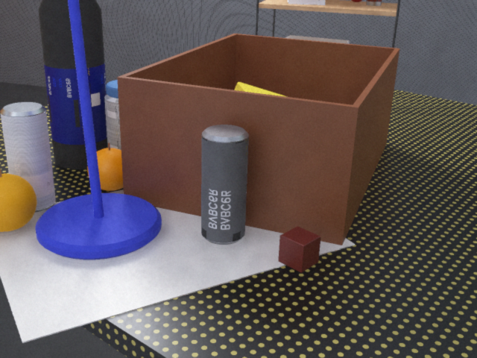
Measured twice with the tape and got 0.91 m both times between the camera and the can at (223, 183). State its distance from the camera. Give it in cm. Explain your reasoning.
Depth: about 91.0 cm, as given
No estimate is needed, so the answer is 91.0 cm.
